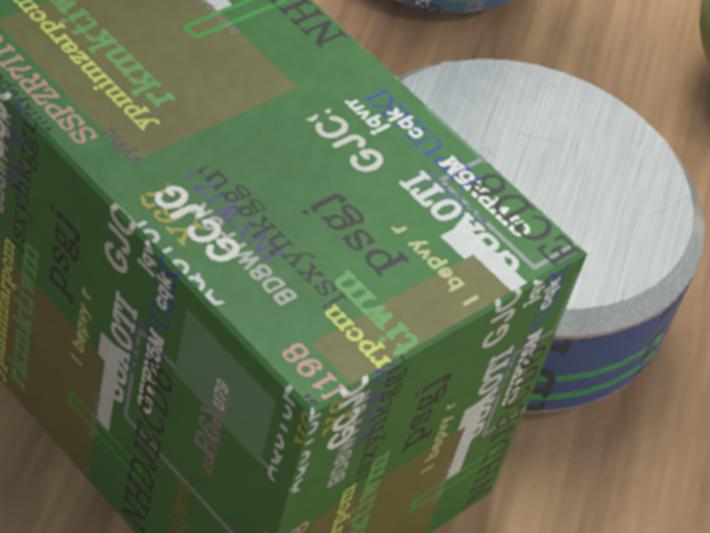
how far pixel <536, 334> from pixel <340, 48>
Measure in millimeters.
around 69 mm
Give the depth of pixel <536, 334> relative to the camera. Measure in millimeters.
around 380 mm
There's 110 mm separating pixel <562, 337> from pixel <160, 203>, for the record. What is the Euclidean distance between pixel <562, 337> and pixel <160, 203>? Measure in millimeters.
110 mm
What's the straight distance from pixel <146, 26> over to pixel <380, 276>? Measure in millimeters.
around 78 mm
